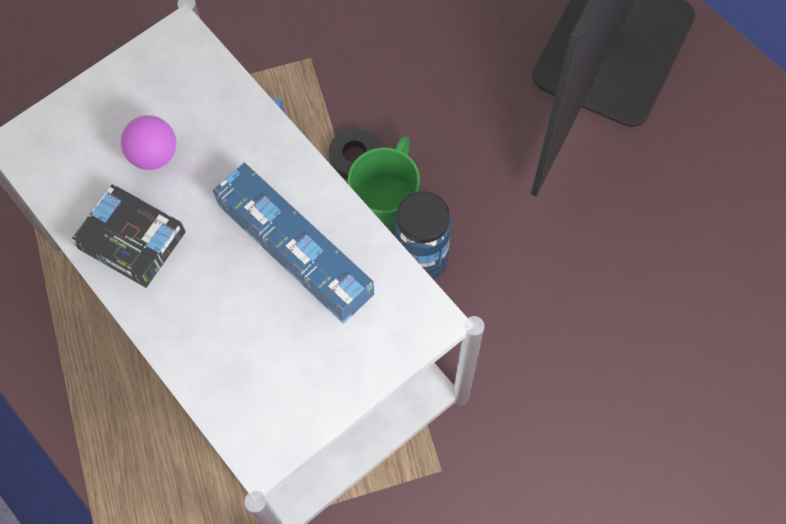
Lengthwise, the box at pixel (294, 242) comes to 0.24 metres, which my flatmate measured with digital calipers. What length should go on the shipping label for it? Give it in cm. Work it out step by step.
Real span = 24.0 cm (your figure)
Answer: 24.0 cm
